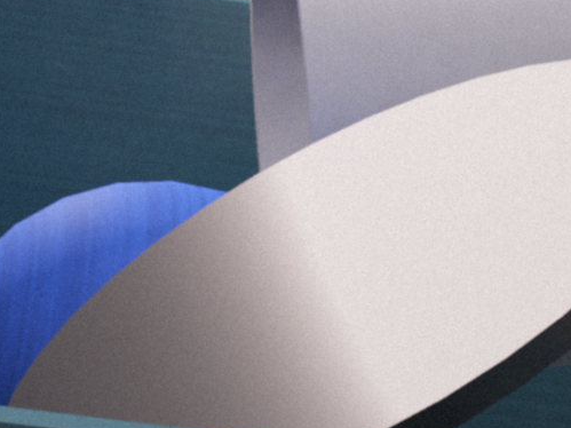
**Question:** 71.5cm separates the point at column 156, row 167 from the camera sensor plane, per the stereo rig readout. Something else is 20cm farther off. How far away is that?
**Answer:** 91.5cm

